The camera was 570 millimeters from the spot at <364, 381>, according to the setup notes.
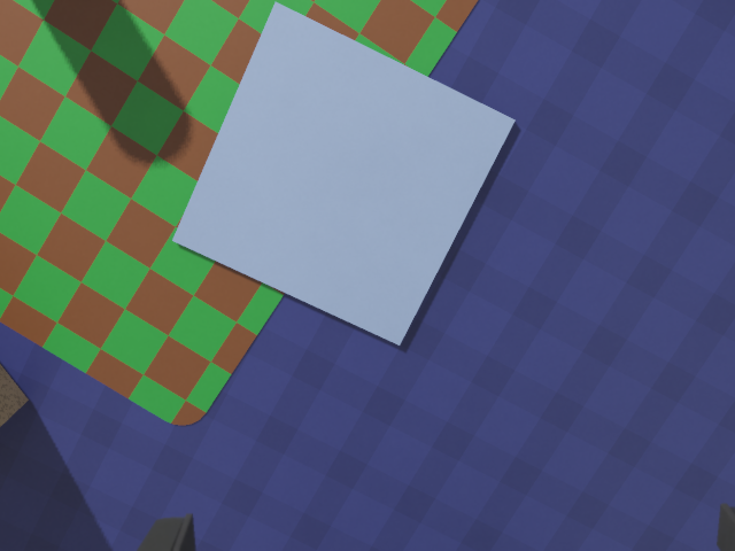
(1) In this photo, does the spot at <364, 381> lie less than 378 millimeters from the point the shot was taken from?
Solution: No.
